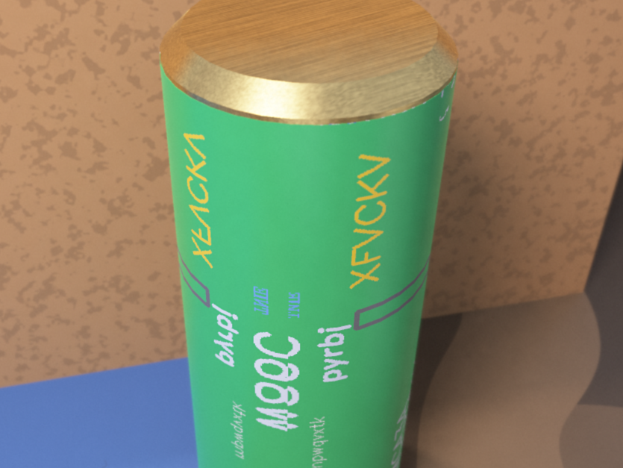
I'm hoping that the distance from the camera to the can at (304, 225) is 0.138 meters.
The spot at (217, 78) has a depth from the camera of 0.129 meters.
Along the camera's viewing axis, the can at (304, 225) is 0.137 meters out.
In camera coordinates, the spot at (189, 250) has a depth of 0.155 meters.
